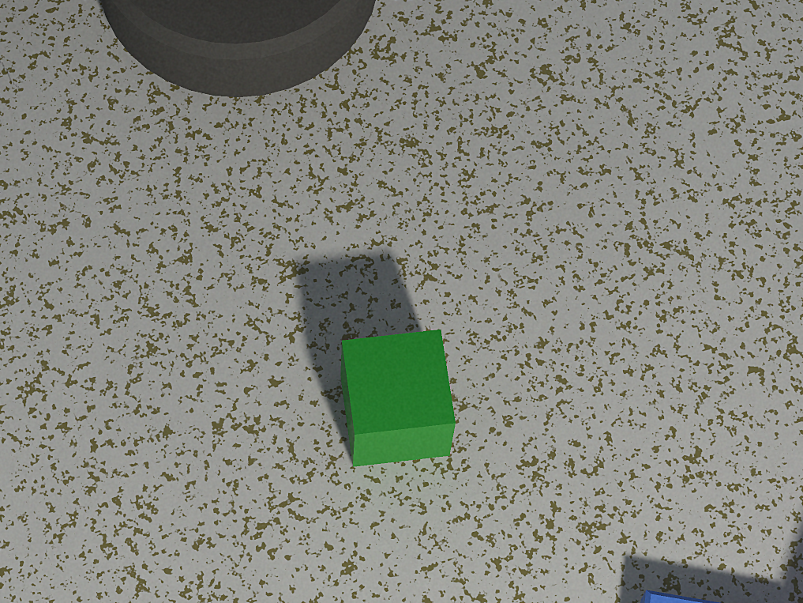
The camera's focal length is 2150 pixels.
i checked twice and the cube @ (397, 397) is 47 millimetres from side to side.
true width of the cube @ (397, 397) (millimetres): 47
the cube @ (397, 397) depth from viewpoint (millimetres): 945
